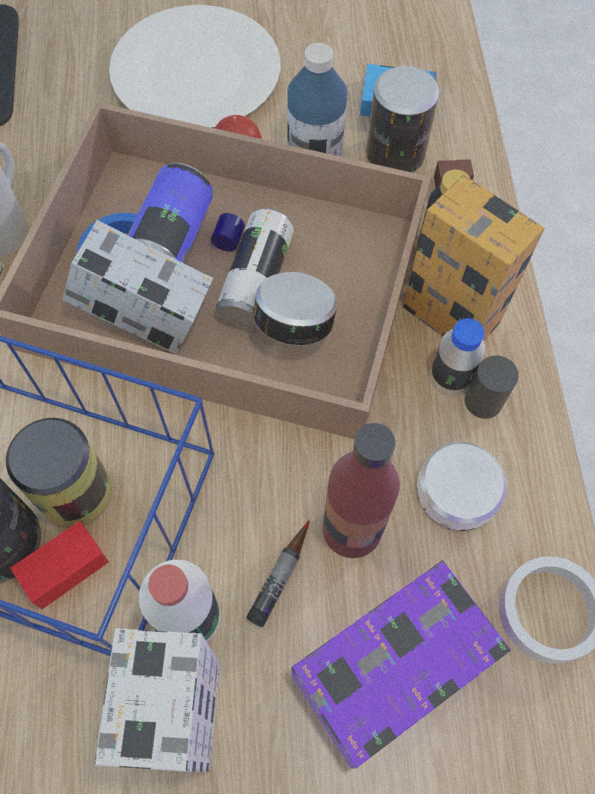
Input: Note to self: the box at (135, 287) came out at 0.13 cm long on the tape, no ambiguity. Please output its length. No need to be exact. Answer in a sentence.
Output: About 0.13m, going by the photo. Is 0.13 cm a typo?
